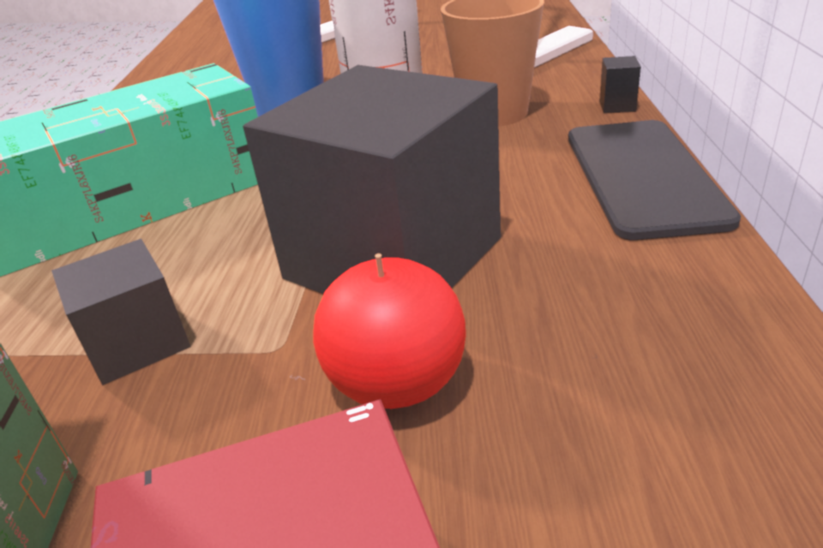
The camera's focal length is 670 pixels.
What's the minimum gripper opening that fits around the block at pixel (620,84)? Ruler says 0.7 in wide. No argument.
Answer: 0.7 in
